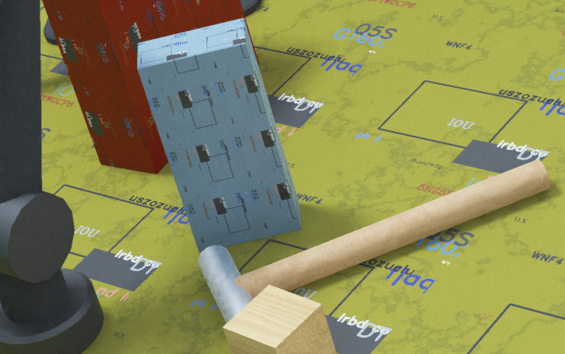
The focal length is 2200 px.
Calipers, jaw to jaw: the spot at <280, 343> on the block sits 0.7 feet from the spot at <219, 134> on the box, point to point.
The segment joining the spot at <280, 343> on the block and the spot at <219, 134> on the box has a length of 0.7 feet.
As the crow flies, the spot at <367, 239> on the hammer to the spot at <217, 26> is 0.7 feet.
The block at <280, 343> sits 5.2 feet from the camera.
